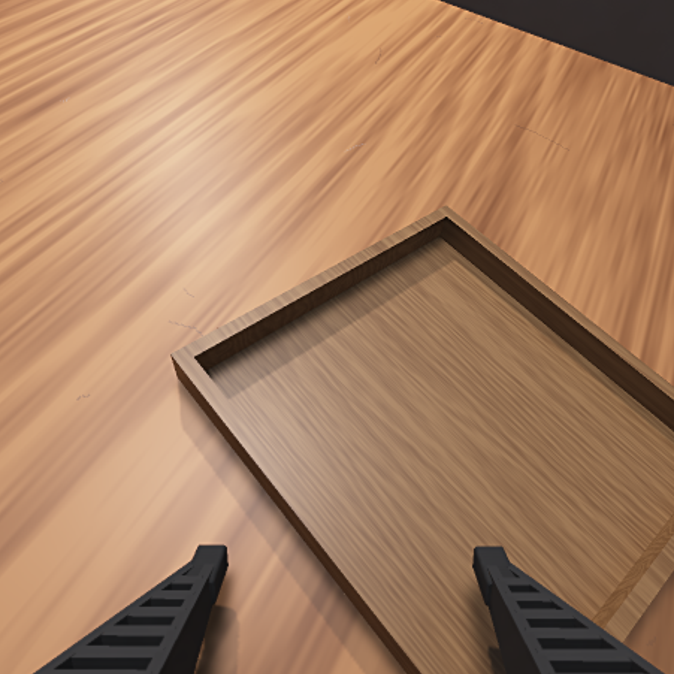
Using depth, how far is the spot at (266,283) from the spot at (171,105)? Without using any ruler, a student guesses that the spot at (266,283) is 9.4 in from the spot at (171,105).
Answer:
5.1 in
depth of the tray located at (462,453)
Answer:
6.7 in
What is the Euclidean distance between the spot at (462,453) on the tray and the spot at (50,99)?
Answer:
10.3 in
